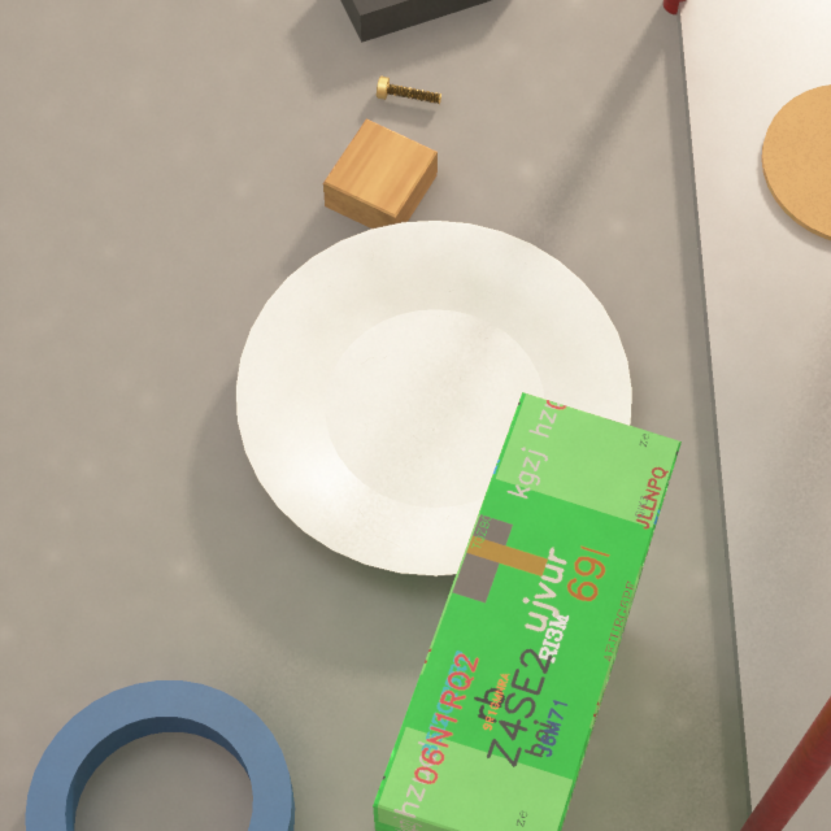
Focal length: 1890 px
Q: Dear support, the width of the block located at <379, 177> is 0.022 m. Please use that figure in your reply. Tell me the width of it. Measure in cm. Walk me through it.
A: Actual size = 2.2 cm (your figure)
No estimate is needed, so the answer is 2.2 cm.
